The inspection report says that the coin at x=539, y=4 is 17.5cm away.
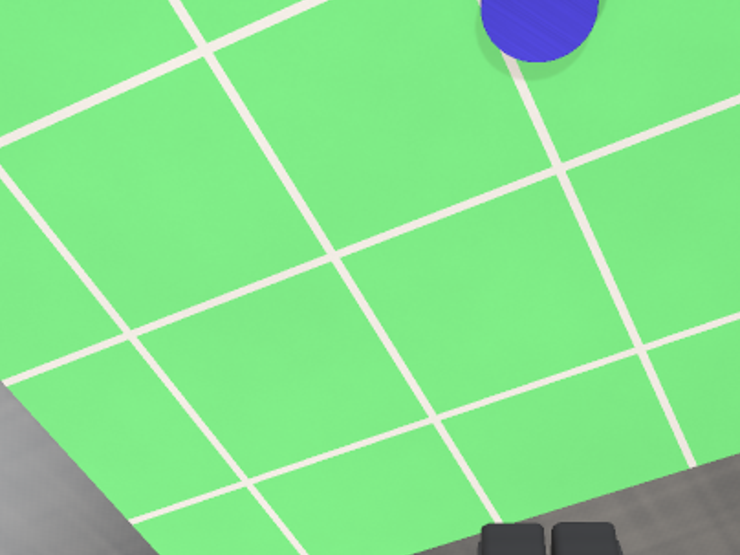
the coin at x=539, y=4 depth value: 17.5cm
